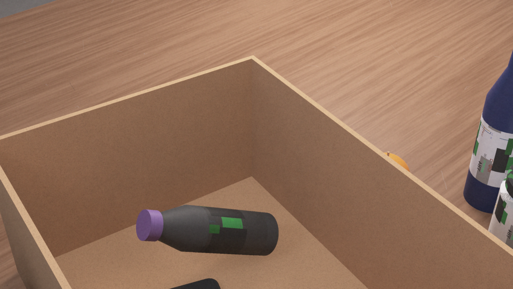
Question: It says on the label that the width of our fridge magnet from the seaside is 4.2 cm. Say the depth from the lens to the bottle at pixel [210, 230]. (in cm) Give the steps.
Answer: Physical size ≈ 4.6 cm
Edge pixels: (206, 253), (208, 206)
Size in pixels = sqrt((208 - 206)^2 + (253 - 206)^2) = 47 px
Focal length ≈ 680 px
Distance = focal length * physical size / size in pixels = 680 * 4.6 / 47 = 66.6 cm
